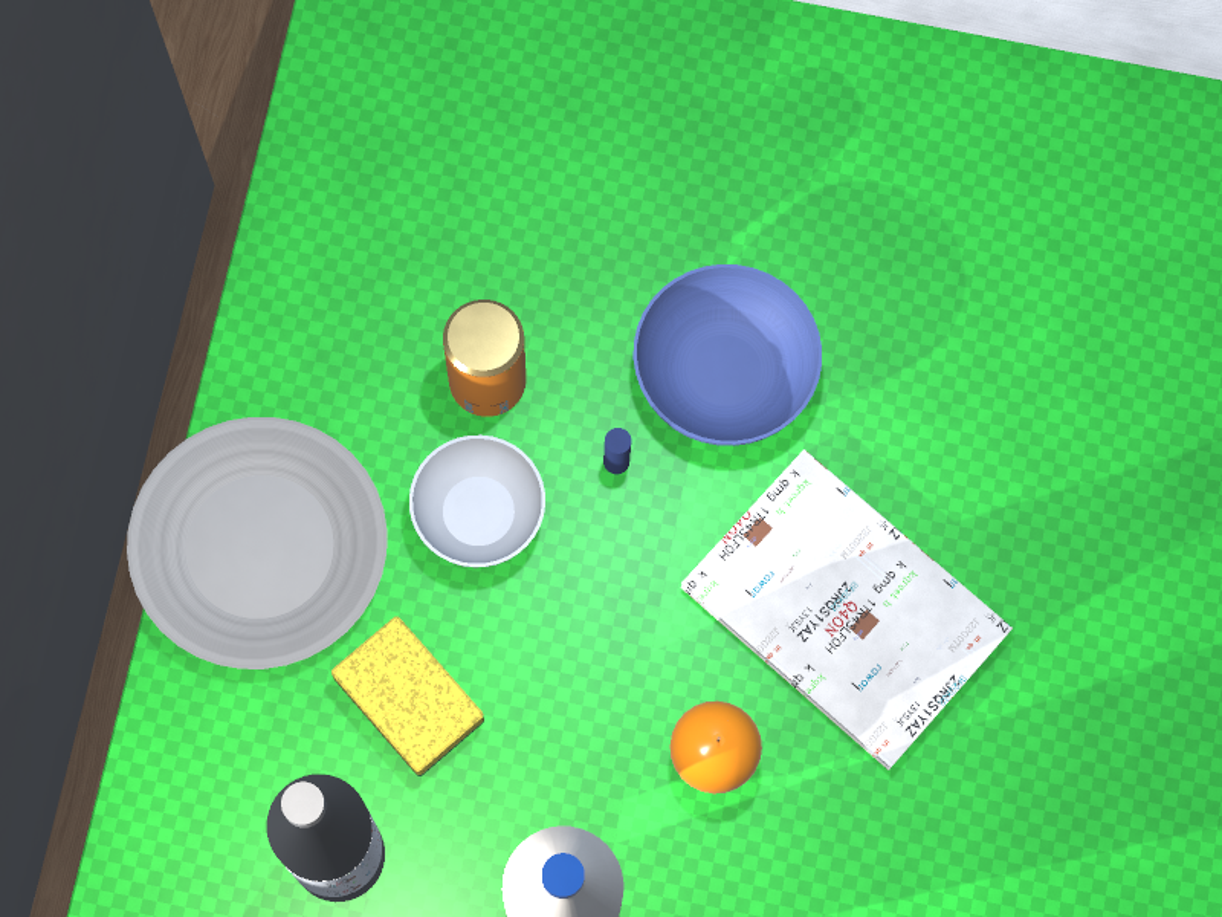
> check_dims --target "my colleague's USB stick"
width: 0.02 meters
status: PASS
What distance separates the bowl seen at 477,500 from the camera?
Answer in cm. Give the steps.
Physical size ~ 11.2 cm
Endpoints: (410, 501), (544, 501)
Size in pixels = 544 - 410 = 134 px
Focal length ~ 2590 px
Depth = focal length * physical size / size in pixels = 2590 * 11.2 / 134 = 216.5 cm
